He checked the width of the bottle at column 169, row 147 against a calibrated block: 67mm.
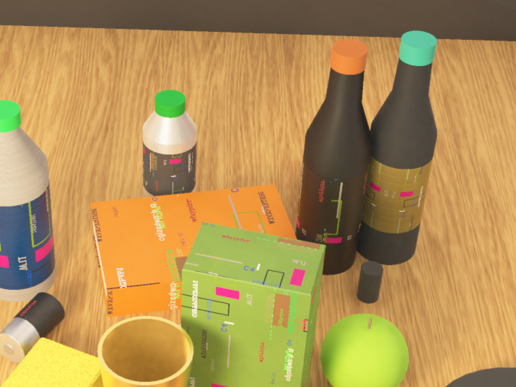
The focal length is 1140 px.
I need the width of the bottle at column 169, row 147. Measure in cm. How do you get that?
Real size ≈ 6.7 cm (from the question)
There's nothing to calculate: the width is 6.7 cm.
